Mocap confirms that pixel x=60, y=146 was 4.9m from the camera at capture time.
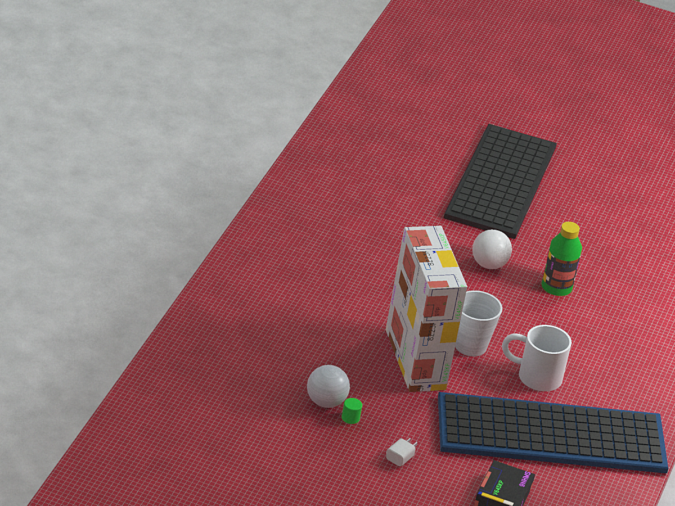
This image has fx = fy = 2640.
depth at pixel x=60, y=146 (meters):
4.9
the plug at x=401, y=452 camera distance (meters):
3.5
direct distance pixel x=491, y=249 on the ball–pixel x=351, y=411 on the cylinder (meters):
0.4
